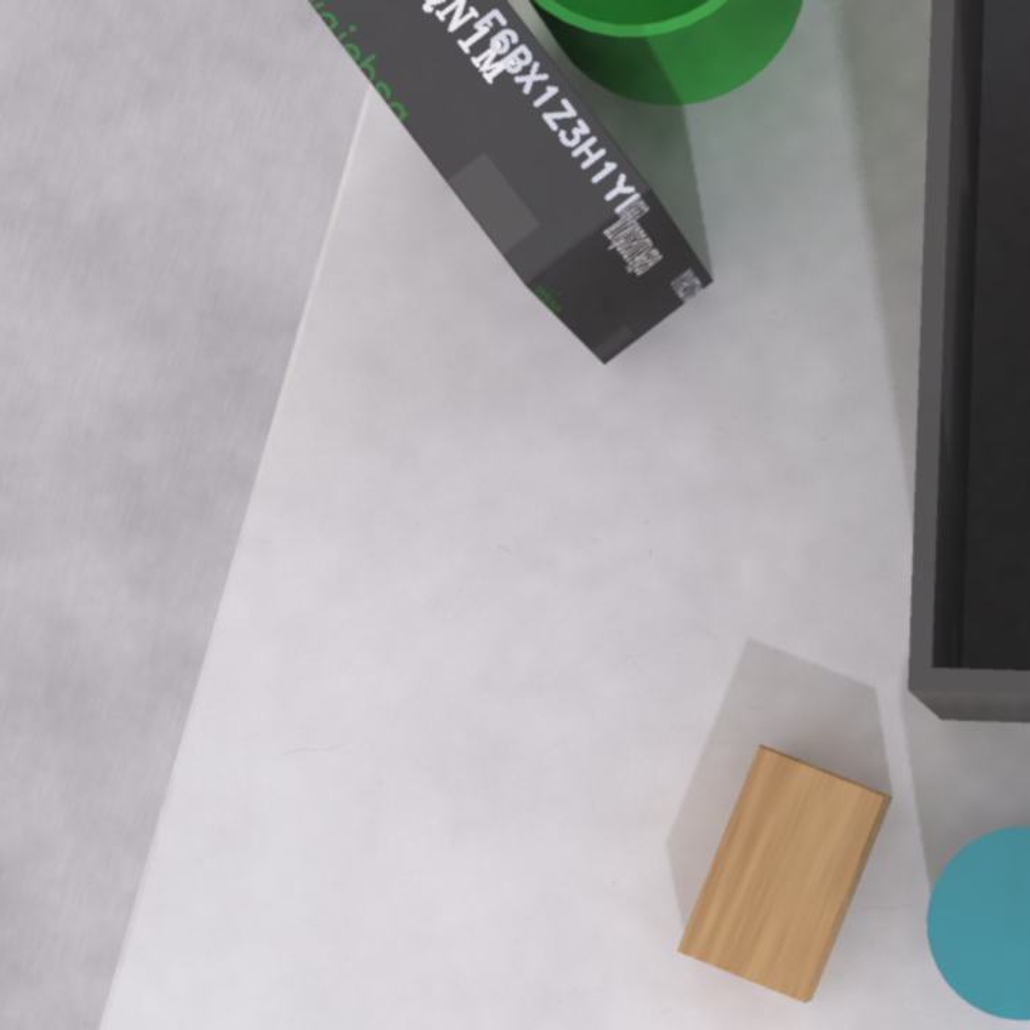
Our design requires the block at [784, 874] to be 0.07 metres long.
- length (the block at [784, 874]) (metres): 0.06
